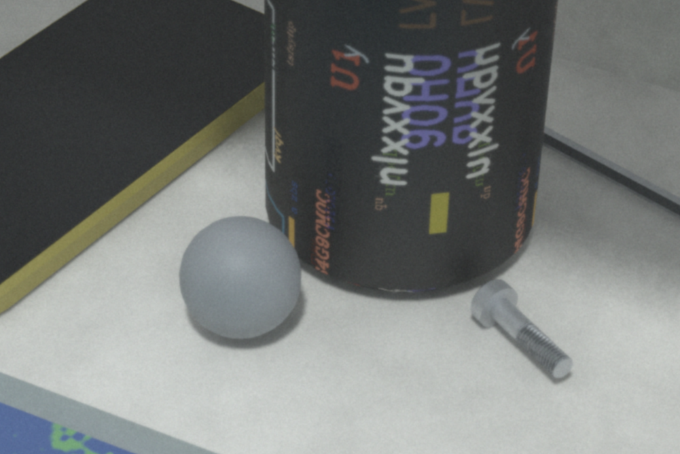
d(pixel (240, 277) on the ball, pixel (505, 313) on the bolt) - 65 millimetres
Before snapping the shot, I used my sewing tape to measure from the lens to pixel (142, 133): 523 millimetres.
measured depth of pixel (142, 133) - 523 millimetres
